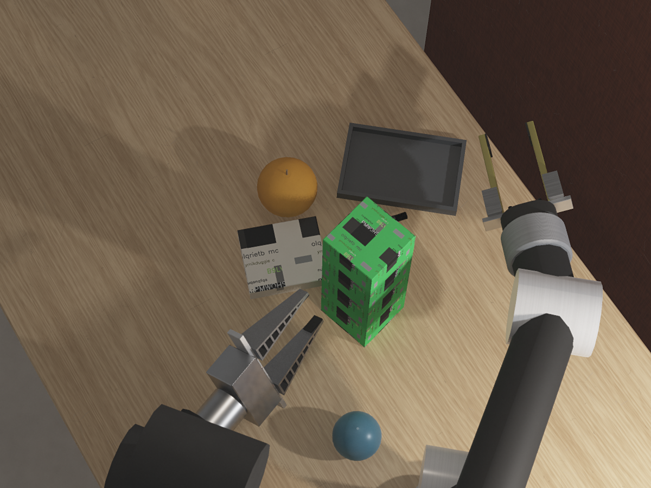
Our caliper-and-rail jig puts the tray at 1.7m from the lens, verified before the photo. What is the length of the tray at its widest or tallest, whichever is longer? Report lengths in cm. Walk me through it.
Distance from the camera ≈ 170.0 cm (given)
Endpoints: (343, 160), (461, 178)
Apparent span = sqrt((461 - 343)^2 + (178 - 160)^2) = 119 px
Focal length ≈ 1370 px
True span = distance from the camera * apparent span / focal length = 170.0 * 119 / 1370 = 14.8 cm
